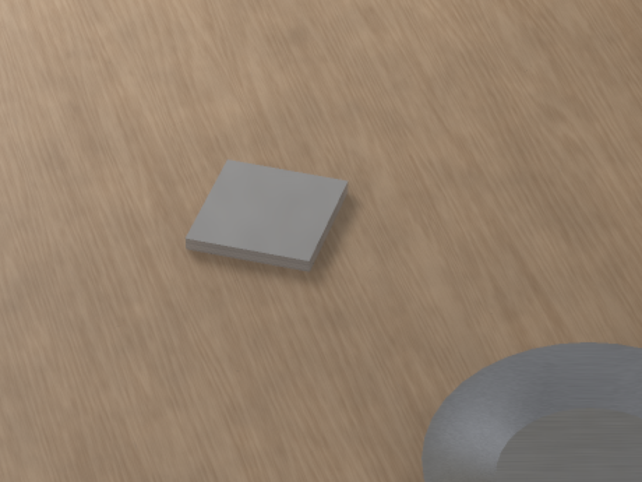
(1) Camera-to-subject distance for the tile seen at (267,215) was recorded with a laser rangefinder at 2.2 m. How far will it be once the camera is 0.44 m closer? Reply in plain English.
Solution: That would be 1.76 m.
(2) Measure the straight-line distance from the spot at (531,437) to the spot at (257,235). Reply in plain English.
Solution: Going straight from the spot at (531,437) to the spot at (257,235) covers 0.27 m.
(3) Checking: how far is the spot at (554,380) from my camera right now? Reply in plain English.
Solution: The distance from the camera to the spot at (554,380) is 2.06 m.
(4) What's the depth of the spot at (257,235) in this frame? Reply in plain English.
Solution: The distance from the camera to the spot at (257,235) is 2.18 m.
